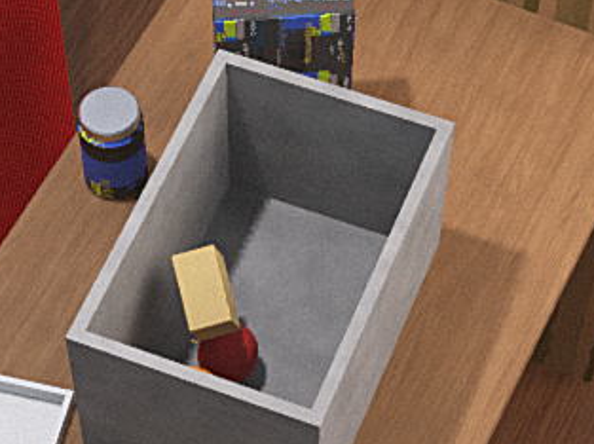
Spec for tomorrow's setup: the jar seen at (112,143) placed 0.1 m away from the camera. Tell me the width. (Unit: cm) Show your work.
Depth ≈ 218.4 cm
Opposite edges: (79, 146), (146, 140)
Size in pixels = √((146 - 79)² + (146 - 140)²) = 67 px
Focal length ≈ 2000 px
Real size = depth · size in pixels / focal length = 218.4 · 67 / 2000 = 7.3 cm
